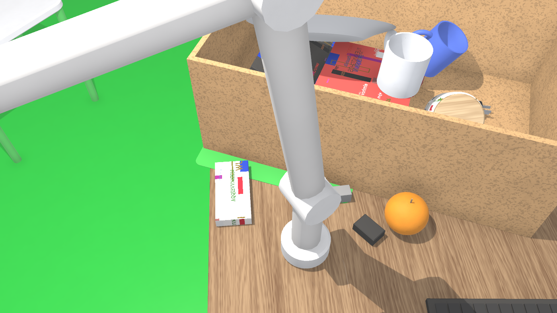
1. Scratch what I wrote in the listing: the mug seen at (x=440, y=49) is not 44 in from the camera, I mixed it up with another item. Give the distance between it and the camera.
36.5 in.
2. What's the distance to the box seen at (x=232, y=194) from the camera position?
33.4 in.
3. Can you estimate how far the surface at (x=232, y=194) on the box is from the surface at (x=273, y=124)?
5.6 in.
